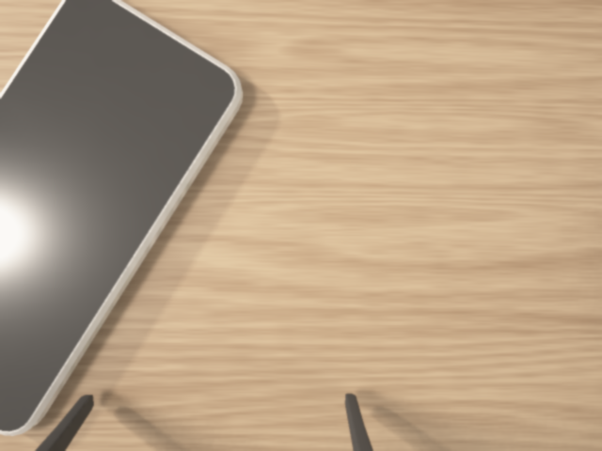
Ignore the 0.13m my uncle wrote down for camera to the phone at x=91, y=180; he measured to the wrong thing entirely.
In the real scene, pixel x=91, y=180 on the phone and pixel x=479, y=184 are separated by 0.134m, point to point.
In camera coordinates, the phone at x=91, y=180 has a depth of 0.159m.
